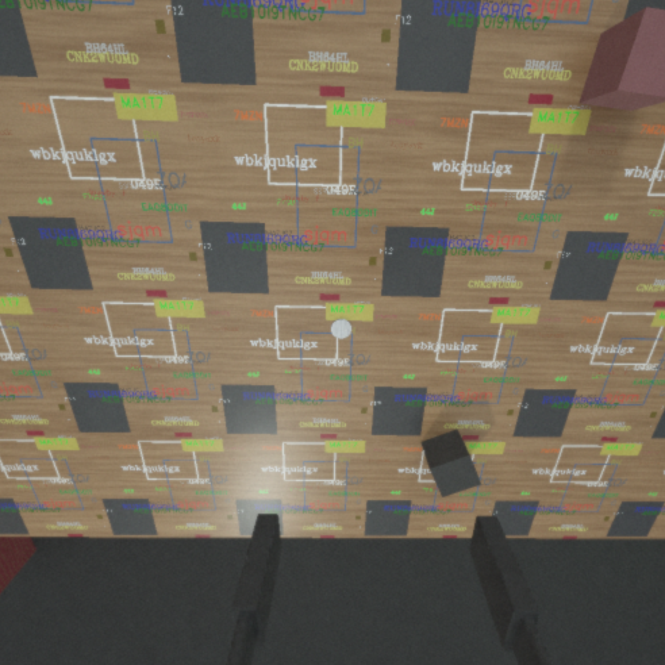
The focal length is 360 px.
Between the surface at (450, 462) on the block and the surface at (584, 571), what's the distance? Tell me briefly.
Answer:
About 173.5 centimeters.
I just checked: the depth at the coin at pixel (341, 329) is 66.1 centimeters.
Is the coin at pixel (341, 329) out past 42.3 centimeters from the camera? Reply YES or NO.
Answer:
YES.
